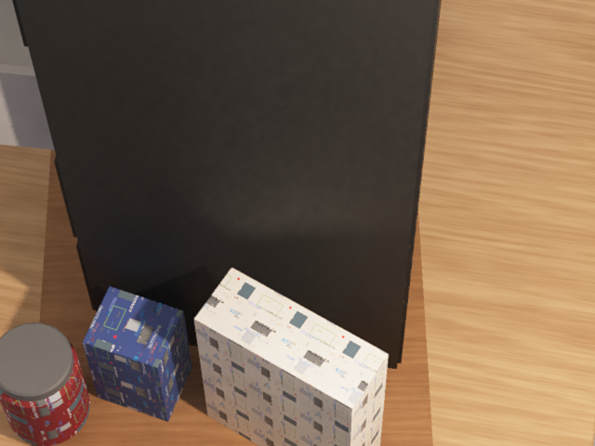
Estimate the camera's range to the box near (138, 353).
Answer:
approx. 150 centimetres
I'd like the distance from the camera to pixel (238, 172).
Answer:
approx. 134 centimetres
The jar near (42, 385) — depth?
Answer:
approx. 149 centimetres
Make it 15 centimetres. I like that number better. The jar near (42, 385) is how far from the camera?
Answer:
approx. 149 centimetres
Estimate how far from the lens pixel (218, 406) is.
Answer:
approx. 156 centimetres
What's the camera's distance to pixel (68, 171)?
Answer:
approx. 138 centimetres
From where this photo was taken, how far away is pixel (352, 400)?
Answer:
approx. 138 centimetres
